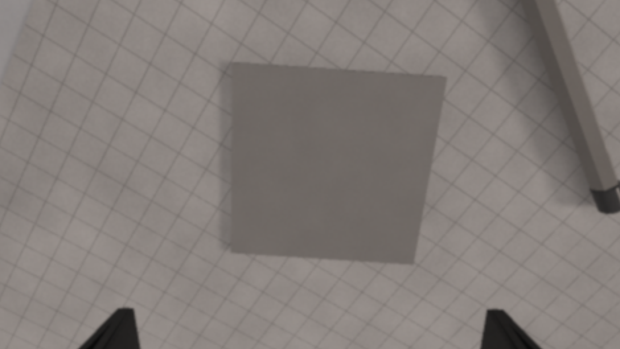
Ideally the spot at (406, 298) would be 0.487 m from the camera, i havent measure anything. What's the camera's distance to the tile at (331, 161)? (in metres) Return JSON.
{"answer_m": 0.165}

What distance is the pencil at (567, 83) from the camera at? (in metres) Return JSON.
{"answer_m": 0.15}

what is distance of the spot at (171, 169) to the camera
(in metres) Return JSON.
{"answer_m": 0.168}

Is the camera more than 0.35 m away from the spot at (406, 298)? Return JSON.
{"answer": false}

